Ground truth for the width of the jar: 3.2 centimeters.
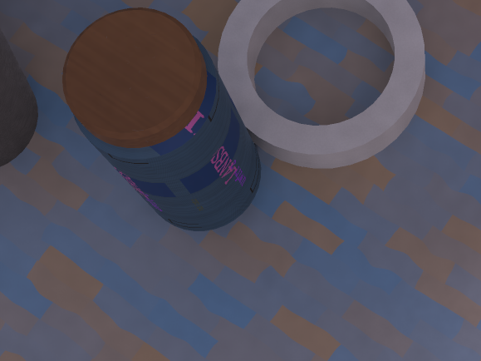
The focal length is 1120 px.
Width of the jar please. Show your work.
Actual size ≈ 3.2 cm, as given
So the width is 3.2 cm.
